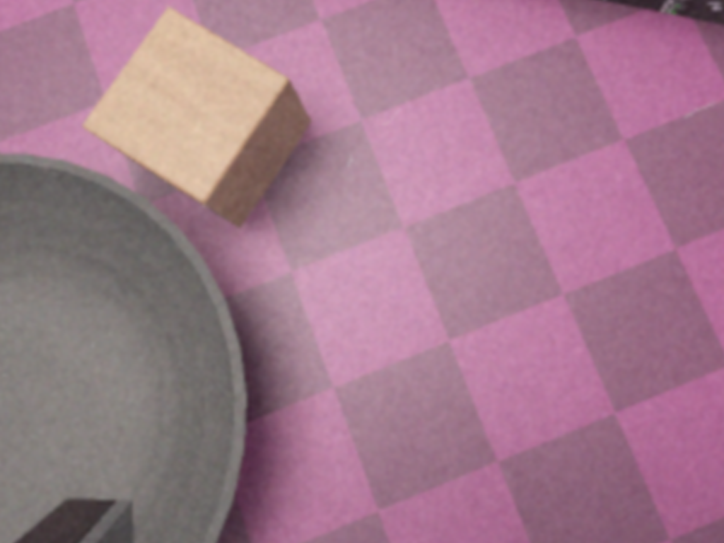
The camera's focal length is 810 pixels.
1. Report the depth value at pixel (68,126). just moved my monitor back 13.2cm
27.1cm
